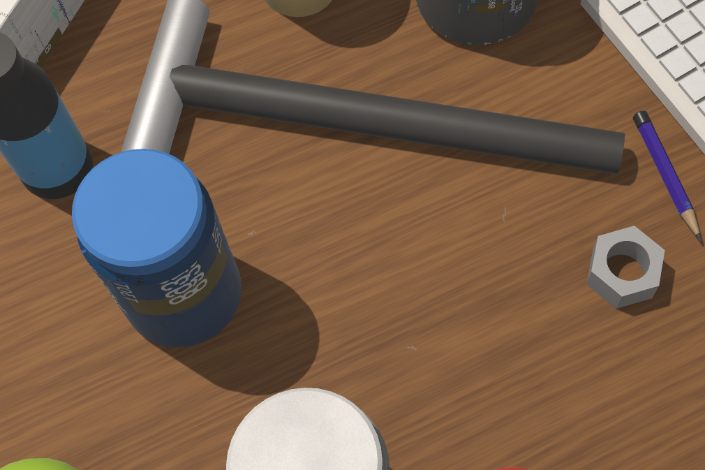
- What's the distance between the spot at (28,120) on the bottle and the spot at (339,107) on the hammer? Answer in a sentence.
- Taking depth into account, the spot at (28,120) on the bottle and the spot at (339,107) on the hammer are 17.6 centimeters apart.
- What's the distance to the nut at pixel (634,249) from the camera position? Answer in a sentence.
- The scene depth at the nut at pixel (634,249) is 65.9 centimeters.
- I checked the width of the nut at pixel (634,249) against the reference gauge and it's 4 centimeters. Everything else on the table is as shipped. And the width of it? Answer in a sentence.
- Edge to edge, the nut at pixel (634,249) spans 4 centimeters.
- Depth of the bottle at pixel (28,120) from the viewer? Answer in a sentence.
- Measured from the camera, the bottle at pixel (28,120) is 60.6 centimeters away.
